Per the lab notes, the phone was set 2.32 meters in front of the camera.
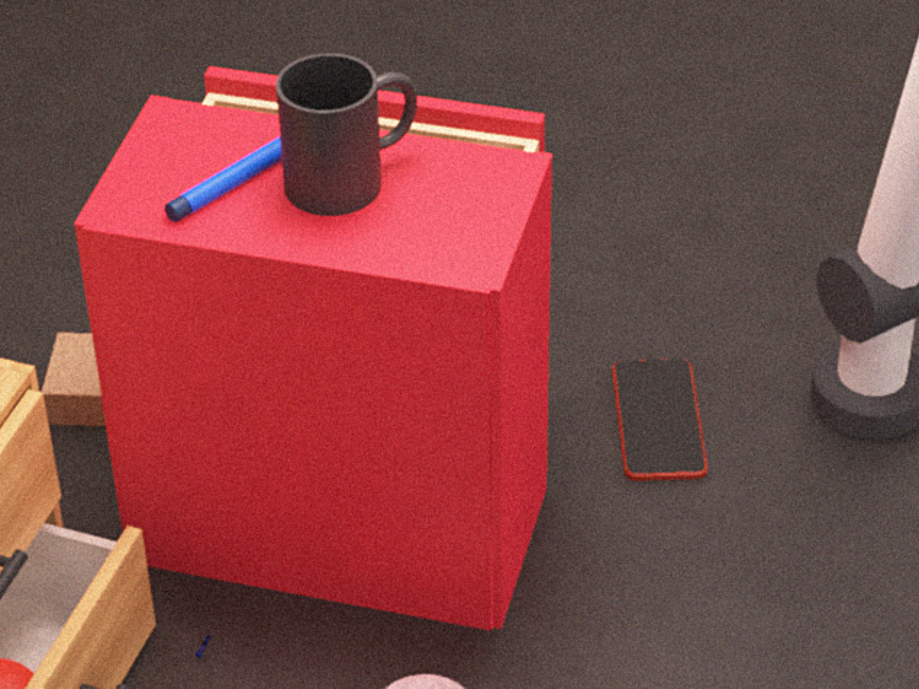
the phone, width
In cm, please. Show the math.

Distance from the camera = 232.0 cm (as stated)
Edge pixels: (620, 424), (699, 415)
Span in pixels = √((699 - 620)² + (424 - 415)²) = 80 px
Focal length ≈ 2380 px
Physical span = distance from the camera · span in pixels / focal length = 232.0 · 80 / 2380 = 7.8 cm
